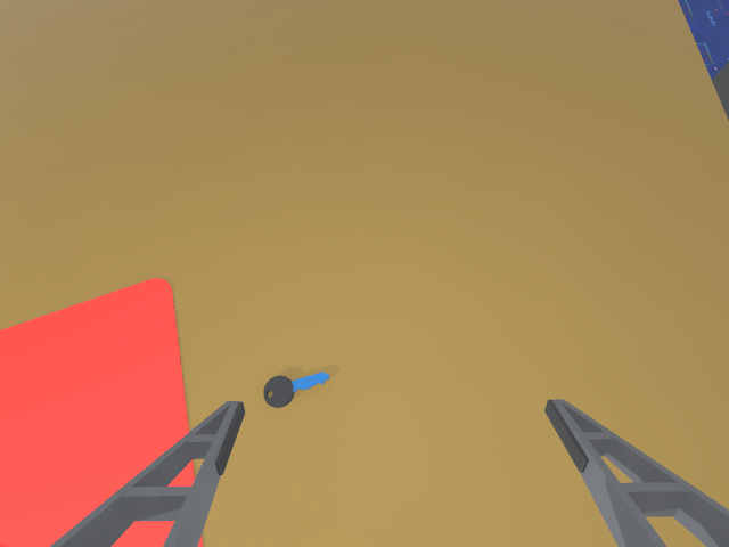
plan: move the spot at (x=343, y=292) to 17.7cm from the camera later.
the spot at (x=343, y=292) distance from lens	24.1cm.
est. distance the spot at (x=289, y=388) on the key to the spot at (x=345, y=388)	3.4cm.
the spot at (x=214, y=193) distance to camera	28.6cm.
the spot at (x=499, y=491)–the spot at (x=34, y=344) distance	30.9cm.
